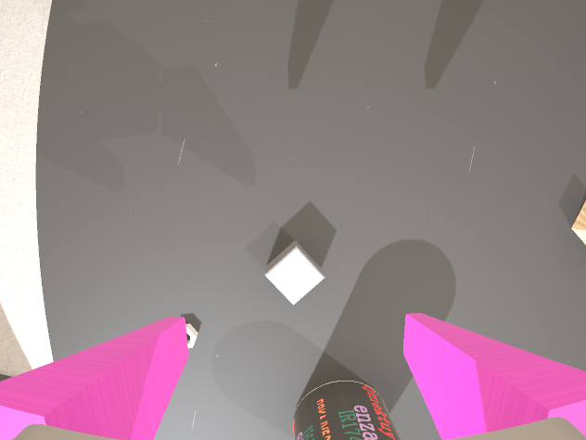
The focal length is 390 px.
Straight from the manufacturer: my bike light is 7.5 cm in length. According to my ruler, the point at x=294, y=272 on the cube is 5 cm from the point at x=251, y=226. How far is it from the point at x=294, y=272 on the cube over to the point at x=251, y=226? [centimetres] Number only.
5
